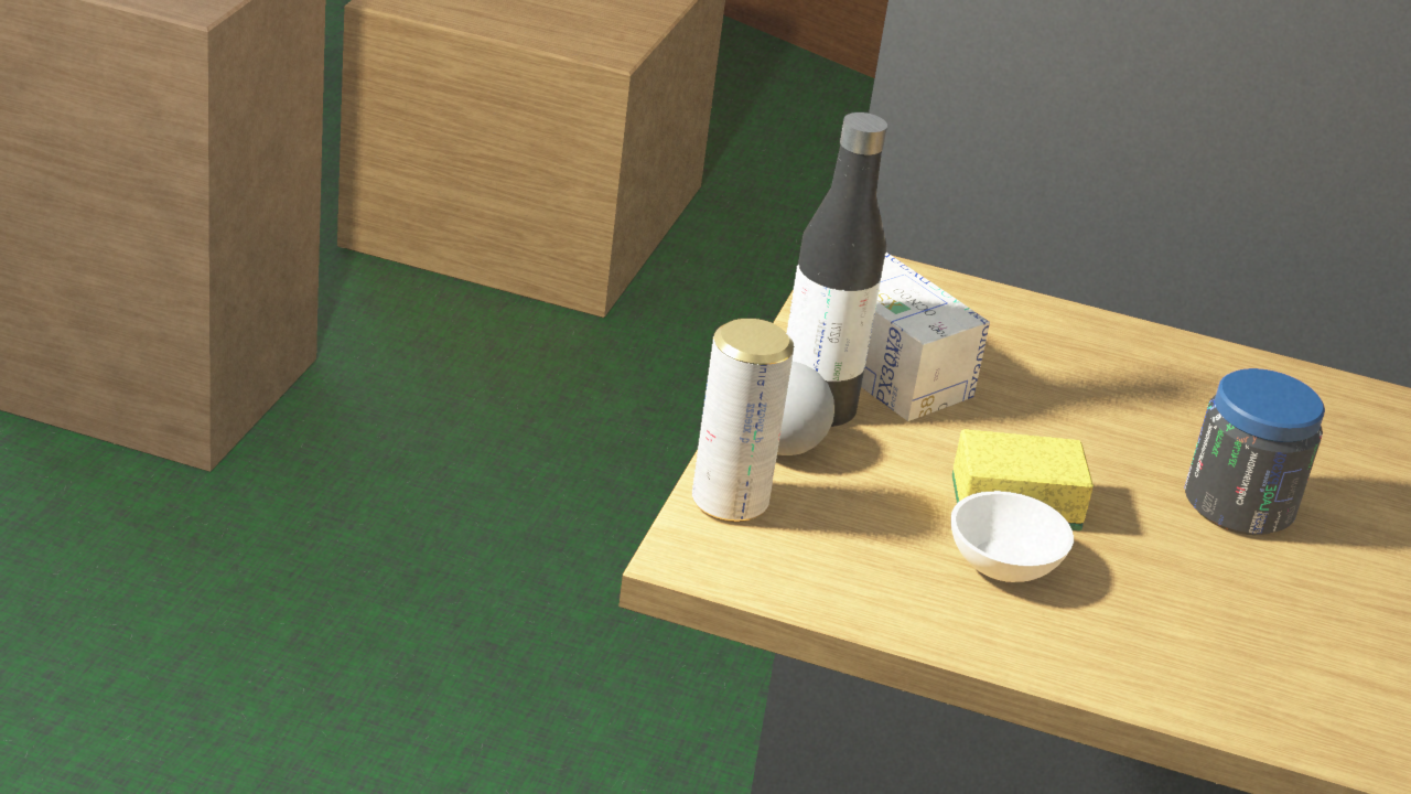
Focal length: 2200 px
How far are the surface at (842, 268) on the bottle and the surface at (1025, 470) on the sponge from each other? They're about 0.19 meters apart.
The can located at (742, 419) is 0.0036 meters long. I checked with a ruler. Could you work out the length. About 0.14 meters, going by the photo. Is 0.0036 meters a typo?
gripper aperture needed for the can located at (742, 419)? Close to 0.05 meters.
